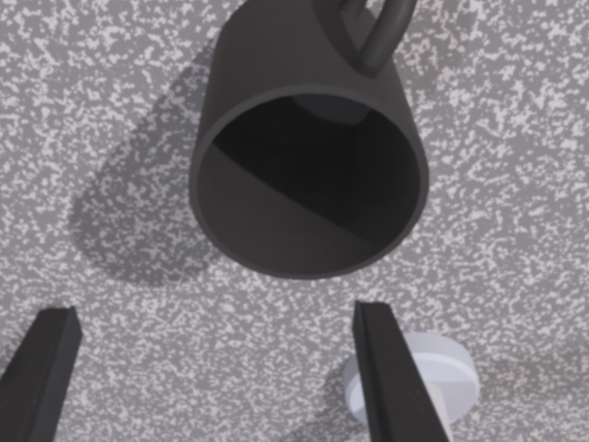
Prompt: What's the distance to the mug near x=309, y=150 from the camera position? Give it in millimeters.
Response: around 303 mm

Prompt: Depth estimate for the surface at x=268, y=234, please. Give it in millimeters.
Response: around 249 mm

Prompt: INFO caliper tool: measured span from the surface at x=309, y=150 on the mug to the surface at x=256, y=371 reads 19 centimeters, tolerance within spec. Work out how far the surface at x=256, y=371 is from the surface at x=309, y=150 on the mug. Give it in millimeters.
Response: 190 mm

